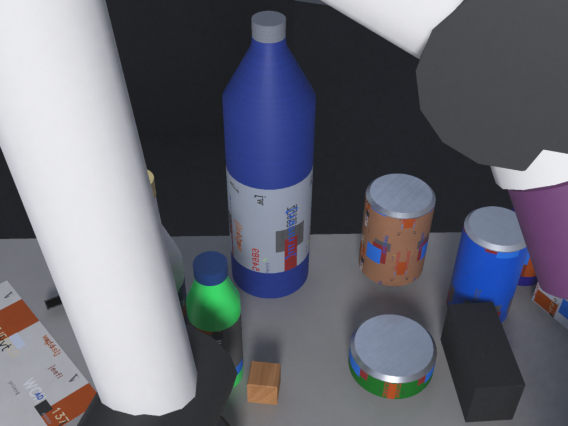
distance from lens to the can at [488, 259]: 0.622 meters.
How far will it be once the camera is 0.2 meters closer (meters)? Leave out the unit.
0.422
